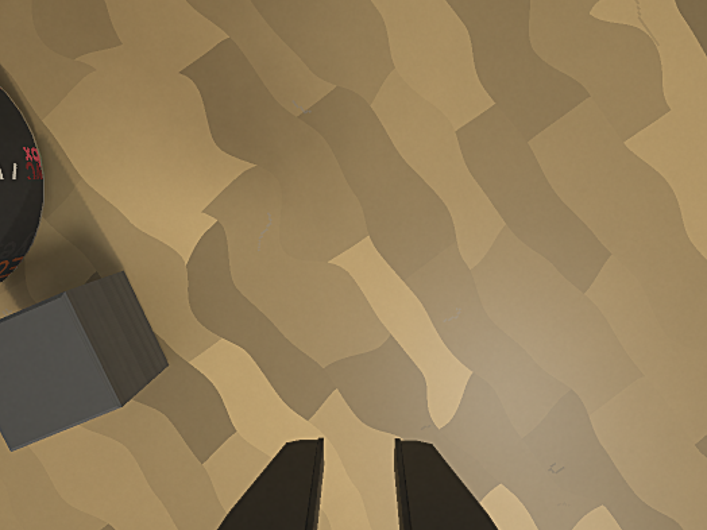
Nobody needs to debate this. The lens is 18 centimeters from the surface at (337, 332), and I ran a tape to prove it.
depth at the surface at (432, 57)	16.4 centimeters
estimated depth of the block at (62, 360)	14.7 centimeters
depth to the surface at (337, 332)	18 centimeters
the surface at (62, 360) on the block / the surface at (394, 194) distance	11 centimeters
